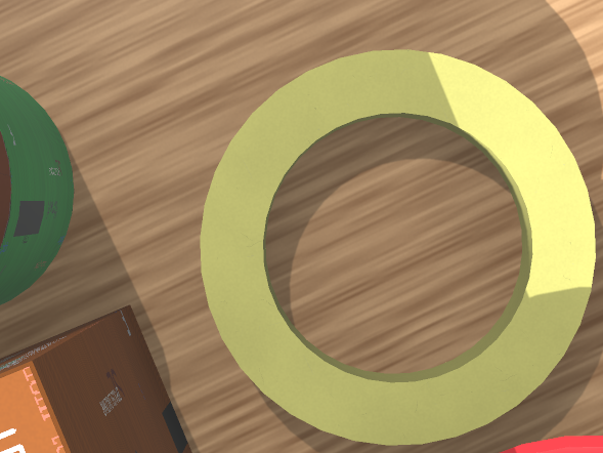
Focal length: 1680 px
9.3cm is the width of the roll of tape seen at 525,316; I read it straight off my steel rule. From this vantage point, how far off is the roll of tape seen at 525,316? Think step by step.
Real span = 9.3 cm (as stated)
Edges: (210, 186), (585, 307)
Apparent span = √((585 - 210)² + (307 - 186)²) = 394 px
Distance from the camera = focal length × real span / apparent span = 1680 × 9.3 / 394 = 39.7 cm
